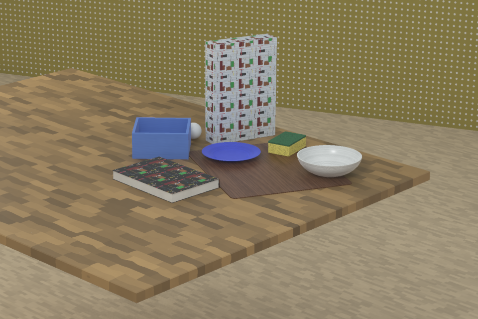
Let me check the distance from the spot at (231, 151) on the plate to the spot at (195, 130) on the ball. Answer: 0.16 metres
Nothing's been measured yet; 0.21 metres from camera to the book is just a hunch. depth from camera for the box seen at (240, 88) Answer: 4.01 metres
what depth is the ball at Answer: 4.05 metres
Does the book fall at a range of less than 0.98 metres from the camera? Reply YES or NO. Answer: NO
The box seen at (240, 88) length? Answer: 0.31 metres
